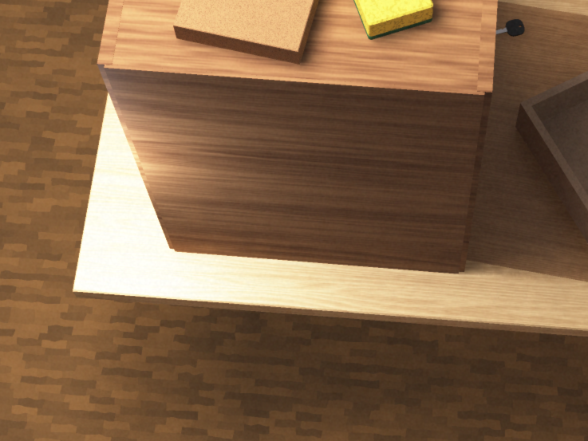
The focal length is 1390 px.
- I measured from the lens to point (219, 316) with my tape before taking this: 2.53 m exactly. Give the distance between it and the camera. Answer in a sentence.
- You said it's 2.53 m.
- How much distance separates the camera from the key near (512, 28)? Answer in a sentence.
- The depth is 2.02 m.
